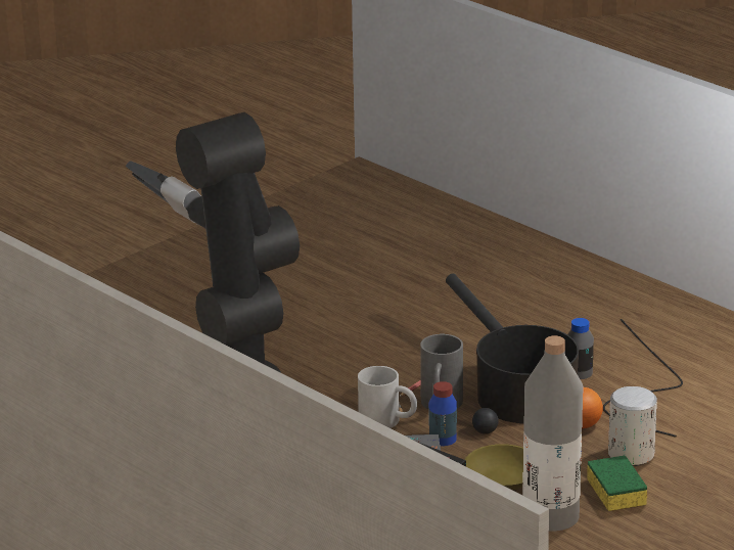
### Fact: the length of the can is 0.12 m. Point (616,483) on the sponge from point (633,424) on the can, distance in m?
It comes to 0.12 m.

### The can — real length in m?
It's 0.12 m, as stated.

